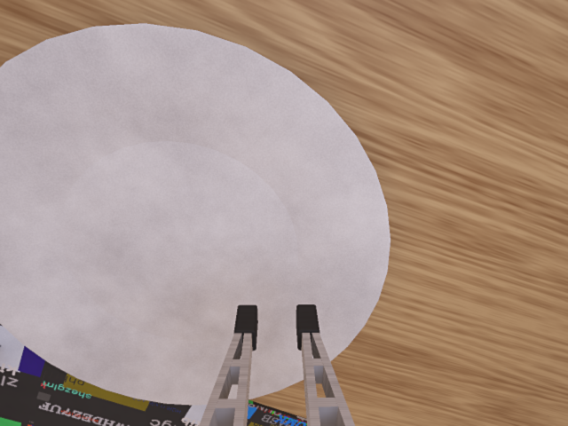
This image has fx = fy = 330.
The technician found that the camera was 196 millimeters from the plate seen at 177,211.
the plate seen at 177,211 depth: 196 millimeters
